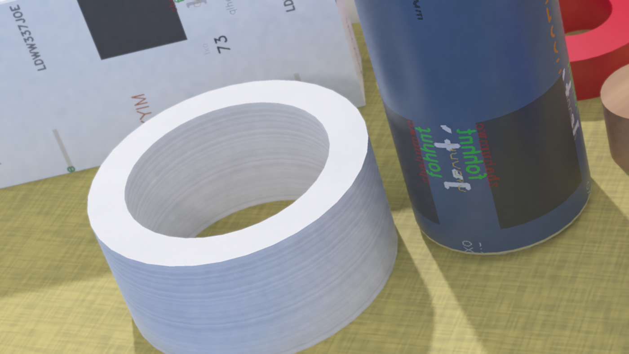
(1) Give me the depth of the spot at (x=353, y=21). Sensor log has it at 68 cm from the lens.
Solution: 68 cm
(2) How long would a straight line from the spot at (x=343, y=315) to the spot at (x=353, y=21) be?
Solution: 19.7 cm
